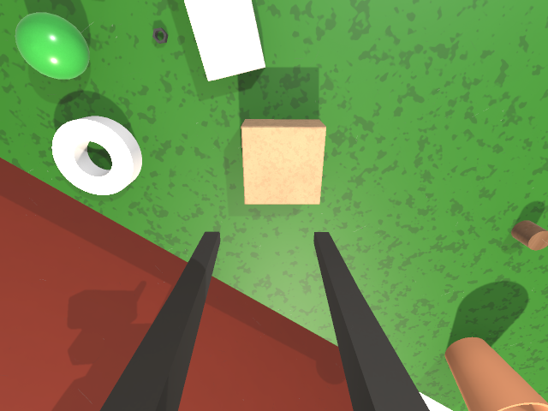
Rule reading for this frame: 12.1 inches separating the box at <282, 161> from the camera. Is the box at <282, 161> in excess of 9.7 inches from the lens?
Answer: Yes
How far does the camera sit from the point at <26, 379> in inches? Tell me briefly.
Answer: Depth: 22.5 inches.
